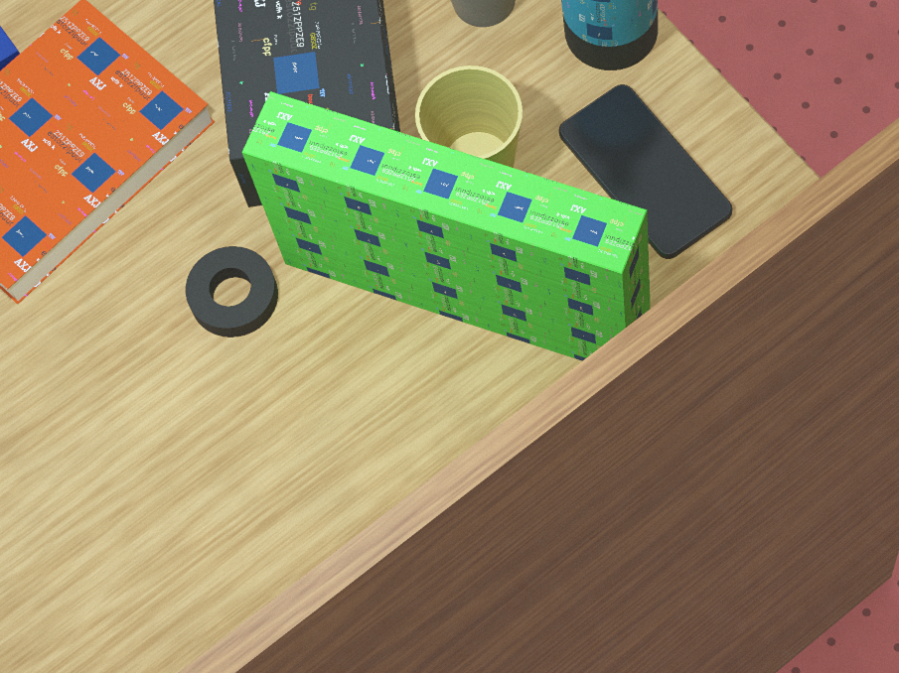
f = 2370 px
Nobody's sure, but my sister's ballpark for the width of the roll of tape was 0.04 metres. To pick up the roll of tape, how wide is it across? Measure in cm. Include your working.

Depth ≈ 181.1 cm
Edge pixels: (192, 311), (271, 271)
Size in pixels = √((271 − 192)² + (311 − 271)²) = 89 px
True size = depth × size in pixels / focal length = 181.1 × 89 / 2370 = 6.8 cm
